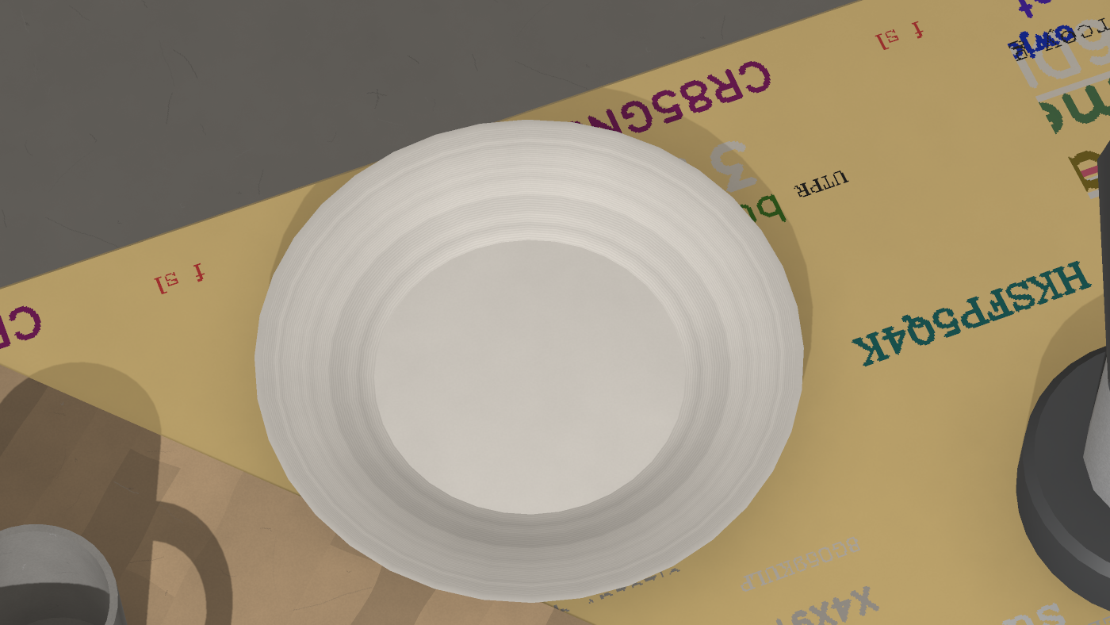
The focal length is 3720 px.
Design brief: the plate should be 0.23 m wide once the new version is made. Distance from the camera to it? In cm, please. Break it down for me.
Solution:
Real size ~ 21.8 cm
Edge pixels: (256, 345), (802, 377)
Size in the image = sqrt((802 - 256)**2 + (377 - 345)**2) = 547 px
Distance = focal length * real size / size in the image = 3720 * 21.8 / 547 = 148.3 cm
